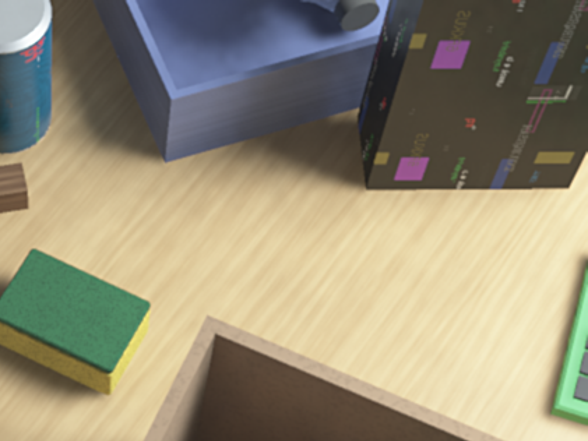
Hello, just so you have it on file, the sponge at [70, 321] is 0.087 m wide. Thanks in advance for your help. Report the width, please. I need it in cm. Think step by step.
Actual span ≈ 8.7 cm (your figure)
So the width is 8.7 cm.
